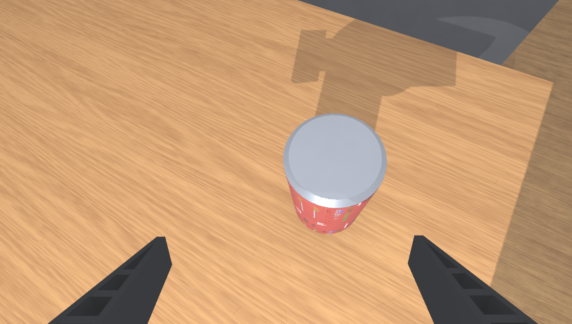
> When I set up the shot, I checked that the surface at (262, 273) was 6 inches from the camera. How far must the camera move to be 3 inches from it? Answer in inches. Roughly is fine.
That would be 3 inches.
